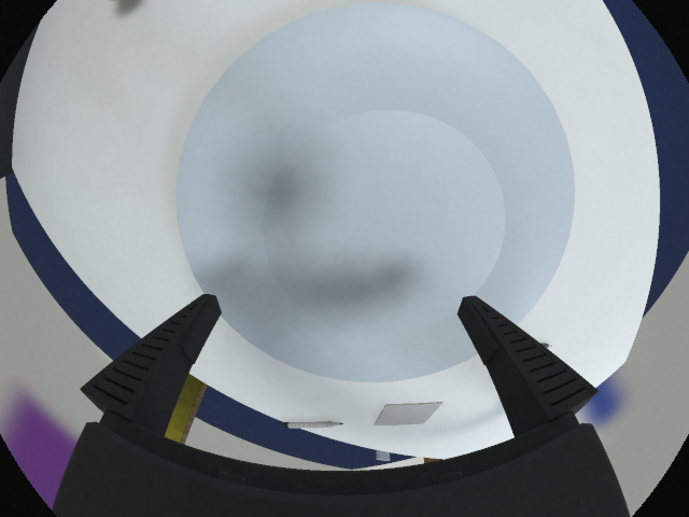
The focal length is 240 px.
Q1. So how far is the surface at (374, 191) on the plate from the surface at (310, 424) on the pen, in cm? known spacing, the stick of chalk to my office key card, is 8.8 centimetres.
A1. 33 centimetres

